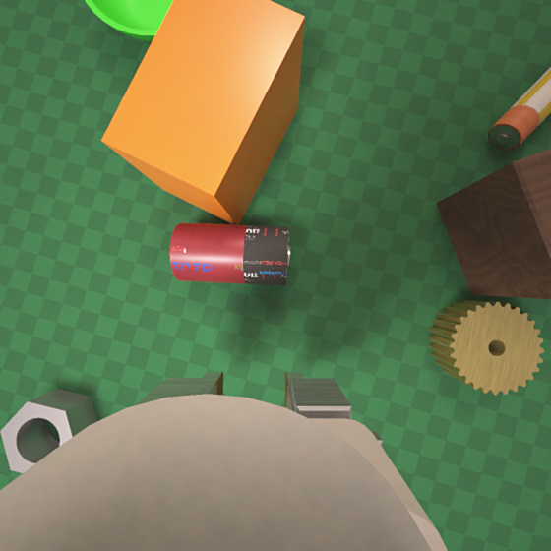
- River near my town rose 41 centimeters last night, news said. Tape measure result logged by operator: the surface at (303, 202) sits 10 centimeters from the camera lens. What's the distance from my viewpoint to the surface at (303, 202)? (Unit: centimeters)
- 10 centimeters
